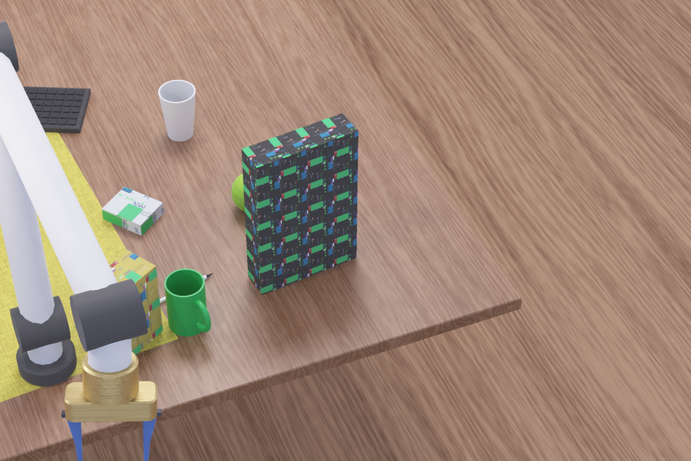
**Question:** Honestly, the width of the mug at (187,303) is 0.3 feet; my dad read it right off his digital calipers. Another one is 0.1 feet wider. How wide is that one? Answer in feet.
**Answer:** 0.4 feet.

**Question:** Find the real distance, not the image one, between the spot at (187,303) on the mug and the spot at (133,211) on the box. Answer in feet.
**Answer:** Approx. 1.4 feet.

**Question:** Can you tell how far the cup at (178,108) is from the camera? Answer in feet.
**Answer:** Approx. 13.5 feet.

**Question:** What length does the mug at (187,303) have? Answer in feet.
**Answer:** Approx. 0.5 feet.

